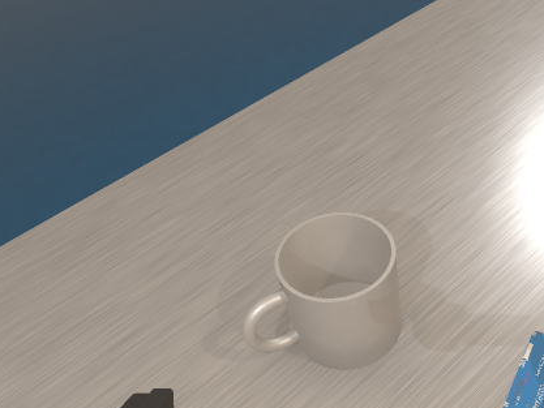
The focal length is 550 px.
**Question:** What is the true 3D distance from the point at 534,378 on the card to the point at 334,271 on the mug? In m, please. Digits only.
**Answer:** 0.167

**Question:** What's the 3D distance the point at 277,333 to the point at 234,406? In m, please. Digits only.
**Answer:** 0.066

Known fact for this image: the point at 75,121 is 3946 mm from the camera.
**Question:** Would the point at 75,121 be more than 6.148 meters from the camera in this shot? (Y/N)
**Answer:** N

